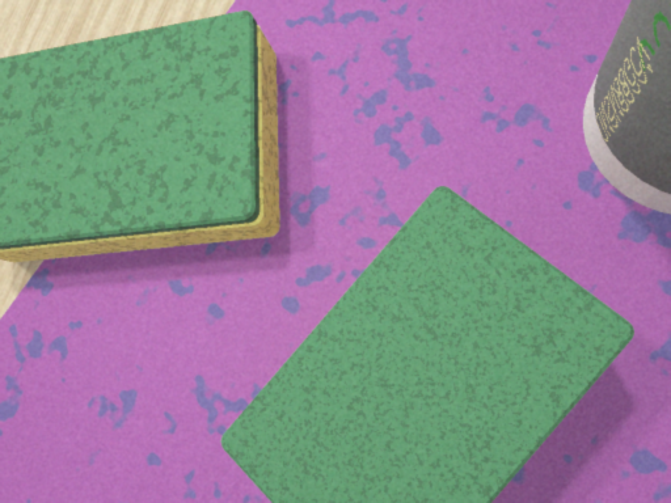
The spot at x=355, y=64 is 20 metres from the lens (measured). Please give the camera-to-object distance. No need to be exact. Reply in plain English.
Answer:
It looks closer to 0.2 metres, so I'd double-check that 20 metres.
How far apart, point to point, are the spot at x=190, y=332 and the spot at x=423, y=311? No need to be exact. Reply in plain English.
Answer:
They're about 0.09 metres apart.
